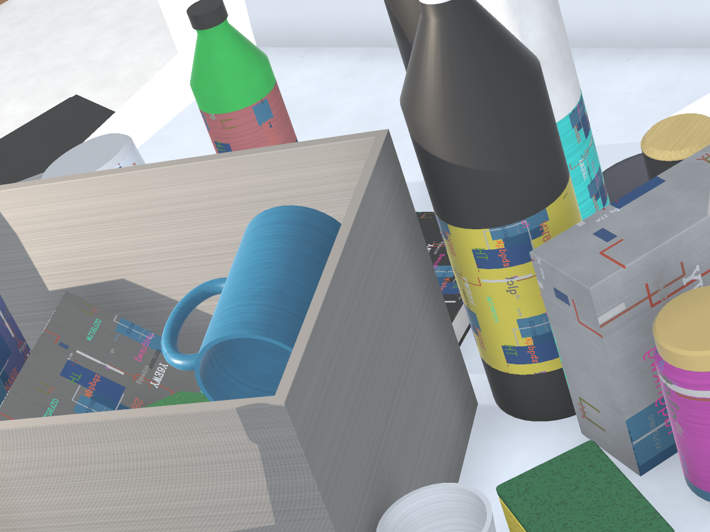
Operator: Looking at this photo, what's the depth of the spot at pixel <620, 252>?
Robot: 104.4 centimeters
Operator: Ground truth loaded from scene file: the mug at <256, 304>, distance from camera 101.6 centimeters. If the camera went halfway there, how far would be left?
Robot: 50.8 centimeters
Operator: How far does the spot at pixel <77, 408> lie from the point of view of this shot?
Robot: 111.1 centimeters
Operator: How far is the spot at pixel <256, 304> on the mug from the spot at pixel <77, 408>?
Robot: 16.5 centimeters
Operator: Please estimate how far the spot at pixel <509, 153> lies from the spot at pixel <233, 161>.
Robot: 17.9 centimeters
